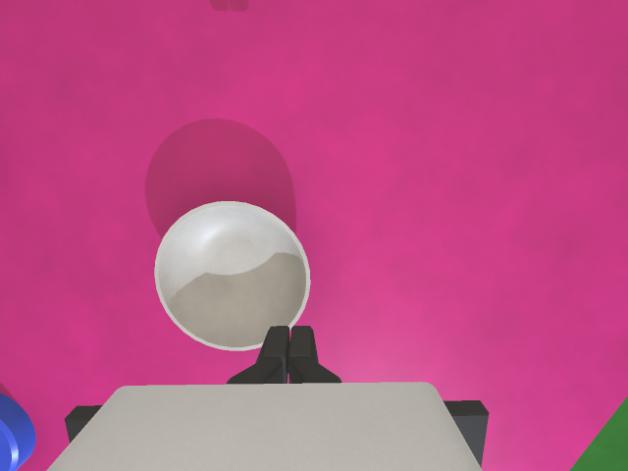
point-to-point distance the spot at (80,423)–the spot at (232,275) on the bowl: 16.3 cm
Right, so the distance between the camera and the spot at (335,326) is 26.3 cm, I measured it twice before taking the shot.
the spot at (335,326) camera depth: 26.3 cm
